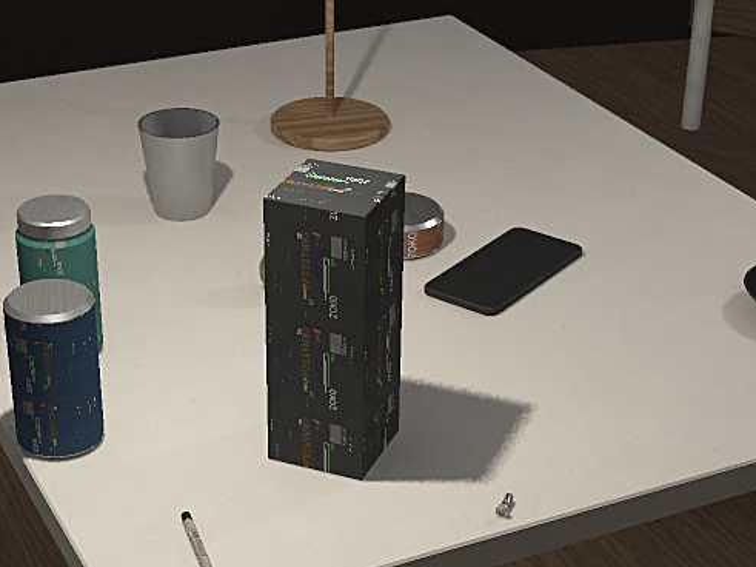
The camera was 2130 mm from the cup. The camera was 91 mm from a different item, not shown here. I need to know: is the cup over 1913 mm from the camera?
Yes.
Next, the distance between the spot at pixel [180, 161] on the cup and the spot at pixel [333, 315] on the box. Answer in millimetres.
610 mm.
